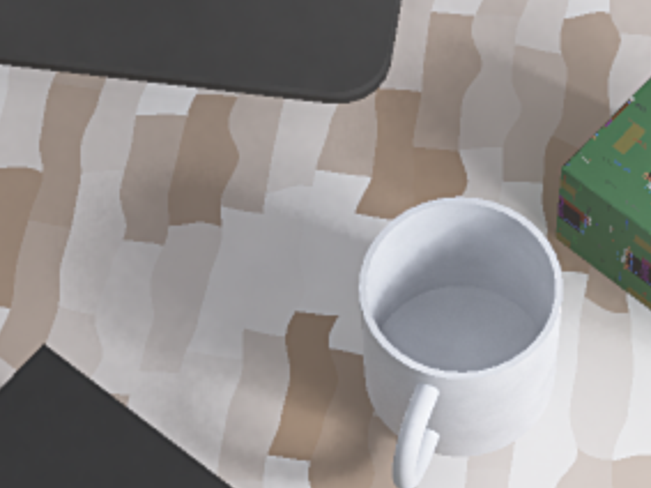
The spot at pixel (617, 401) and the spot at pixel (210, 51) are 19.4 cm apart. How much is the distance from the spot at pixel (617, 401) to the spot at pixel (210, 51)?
That's given as 19.4 cm.
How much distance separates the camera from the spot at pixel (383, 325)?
The camera is 86.3 cm from the spot at pixel (383, 325).
